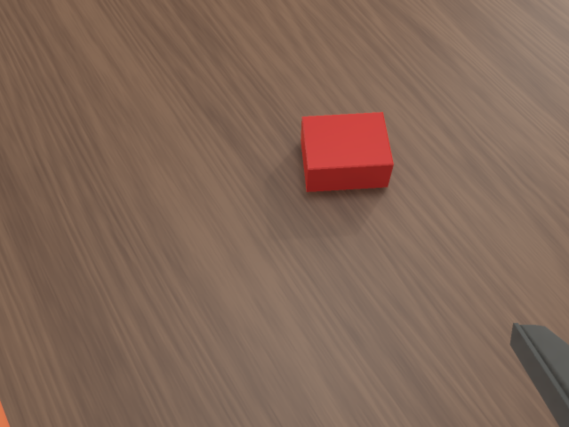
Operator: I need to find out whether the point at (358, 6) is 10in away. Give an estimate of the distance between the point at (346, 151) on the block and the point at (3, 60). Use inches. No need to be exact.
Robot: 9in.
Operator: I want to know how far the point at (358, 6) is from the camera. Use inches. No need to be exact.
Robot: 16in.
